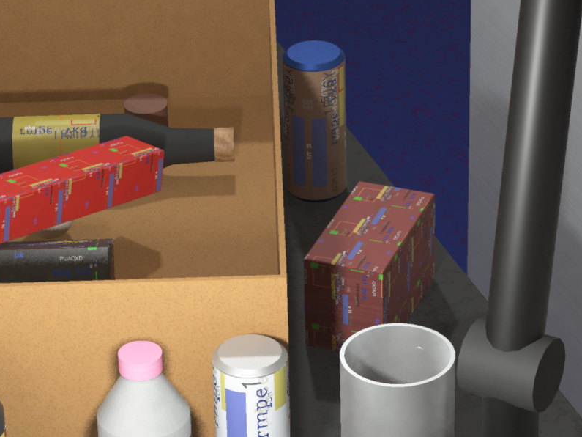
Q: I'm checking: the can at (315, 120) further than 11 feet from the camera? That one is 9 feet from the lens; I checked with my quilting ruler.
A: No
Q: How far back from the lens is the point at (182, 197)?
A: 9 feet.
